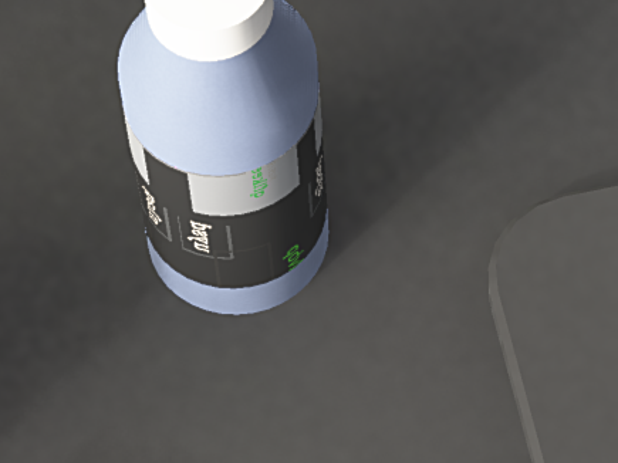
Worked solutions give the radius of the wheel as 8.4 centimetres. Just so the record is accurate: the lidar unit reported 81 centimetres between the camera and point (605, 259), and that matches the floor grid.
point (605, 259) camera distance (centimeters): 81
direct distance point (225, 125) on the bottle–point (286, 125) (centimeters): 1.6
